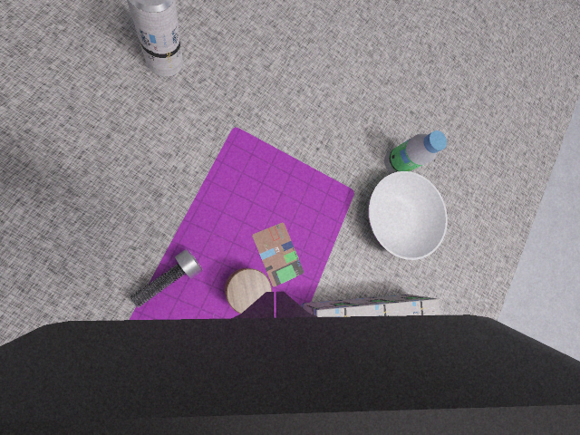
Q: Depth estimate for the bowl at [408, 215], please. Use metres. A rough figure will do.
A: 0.54 metres
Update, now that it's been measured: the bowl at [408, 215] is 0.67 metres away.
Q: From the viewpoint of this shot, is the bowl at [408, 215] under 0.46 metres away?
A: no
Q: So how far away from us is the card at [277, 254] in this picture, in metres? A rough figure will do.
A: 0.59 metres
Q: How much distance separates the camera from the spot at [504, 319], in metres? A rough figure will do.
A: 1.79 metres
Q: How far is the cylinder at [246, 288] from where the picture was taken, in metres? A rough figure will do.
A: 0.5 metres
